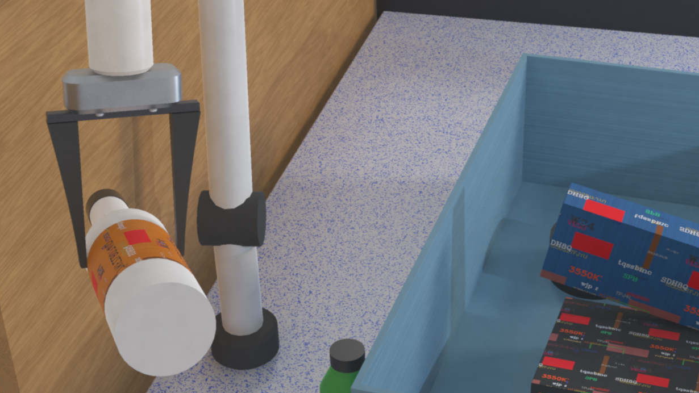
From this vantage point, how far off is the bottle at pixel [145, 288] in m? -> Maybe 0.748 metres.
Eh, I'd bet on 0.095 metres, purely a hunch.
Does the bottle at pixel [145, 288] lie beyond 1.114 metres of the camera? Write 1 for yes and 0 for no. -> 0
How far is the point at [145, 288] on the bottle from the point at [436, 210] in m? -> It's about 0.791 metres.
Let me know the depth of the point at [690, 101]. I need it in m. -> It's roughly 1.423 metres from the lens.
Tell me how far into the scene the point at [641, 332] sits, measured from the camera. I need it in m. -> About 1.202 metres.
